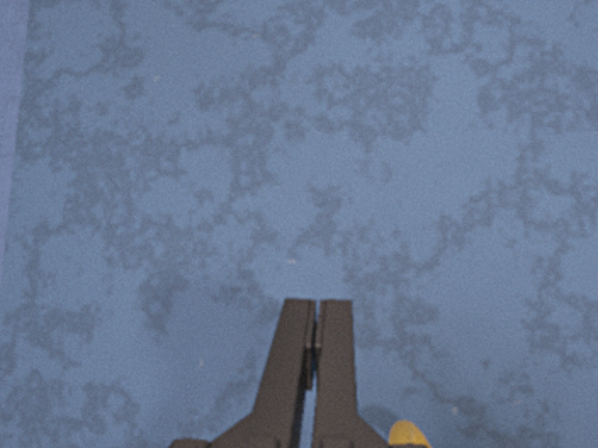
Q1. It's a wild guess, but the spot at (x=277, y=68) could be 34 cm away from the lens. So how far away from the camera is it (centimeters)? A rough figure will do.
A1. The depth of the spot at (x=277, y=68) is 27 cm.

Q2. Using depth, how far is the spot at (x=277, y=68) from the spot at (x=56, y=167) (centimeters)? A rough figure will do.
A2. Taking depth into account, the spot at (x=277, y=68) and the spot at (x=56, y=167) are 14 cm apart.

